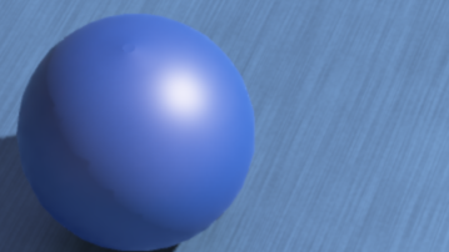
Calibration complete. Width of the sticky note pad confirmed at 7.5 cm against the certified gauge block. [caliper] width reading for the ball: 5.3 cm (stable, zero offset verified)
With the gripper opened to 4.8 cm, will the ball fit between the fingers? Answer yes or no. No
